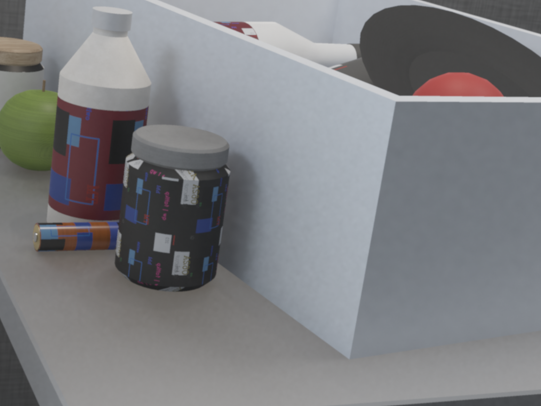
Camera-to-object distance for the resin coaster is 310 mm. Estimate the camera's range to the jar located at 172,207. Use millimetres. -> about 760 mm
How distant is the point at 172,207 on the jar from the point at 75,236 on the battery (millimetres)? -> about 101 mm
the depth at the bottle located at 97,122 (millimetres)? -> about 837 mm
